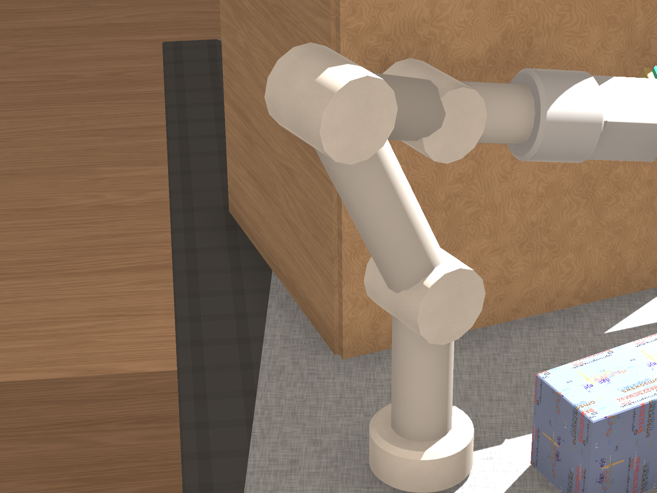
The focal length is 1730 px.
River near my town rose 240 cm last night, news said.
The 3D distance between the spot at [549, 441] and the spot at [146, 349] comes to 158.8 cm.
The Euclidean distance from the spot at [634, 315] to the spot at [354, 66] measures 45.4 cm.
